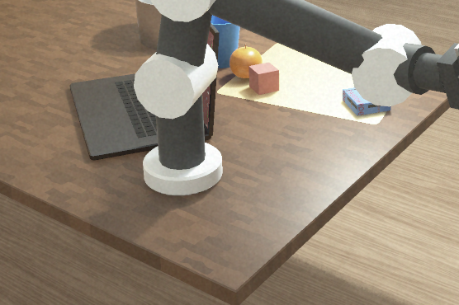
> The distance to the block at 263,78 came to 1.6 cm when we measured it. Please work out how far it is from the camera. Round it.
About 1.6 m, going by the photo. Is 1.6 cm a typo?
